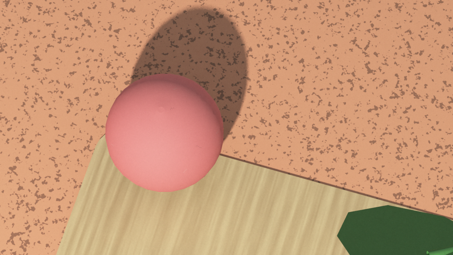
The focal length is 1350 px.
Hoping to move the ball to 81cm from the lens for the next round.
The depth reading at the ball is 62cm.
